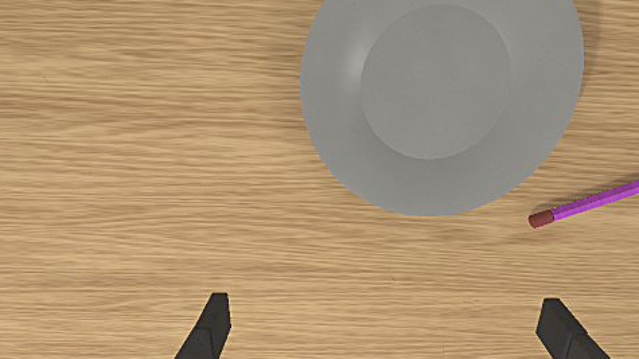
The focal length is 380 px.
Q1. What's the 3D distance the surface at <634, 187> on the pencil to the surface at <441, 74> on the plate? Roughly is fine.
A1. ~15 cm.

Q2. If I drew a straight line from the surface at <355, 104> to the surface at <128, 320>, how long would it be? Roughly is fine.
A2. ~23 cm.

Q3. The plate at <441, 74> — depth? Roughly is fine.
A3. ~22 cm.

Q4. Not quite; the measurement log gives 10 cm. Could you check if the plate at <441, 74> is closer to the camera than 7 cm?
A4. No.

